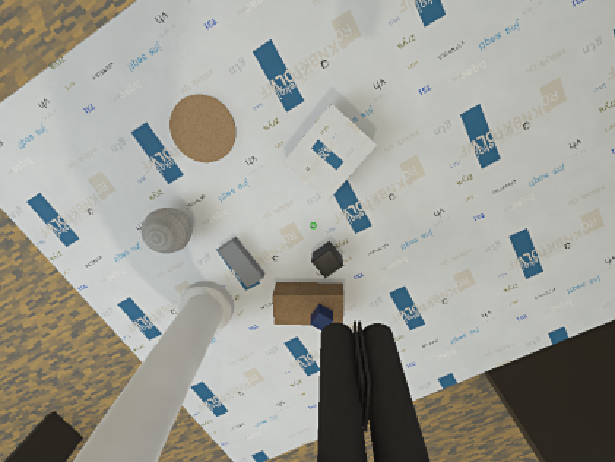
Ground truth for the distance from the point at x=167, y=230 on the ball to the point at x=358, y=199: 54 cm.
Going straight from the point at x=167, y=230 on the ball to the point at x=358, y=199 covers 54 cm.
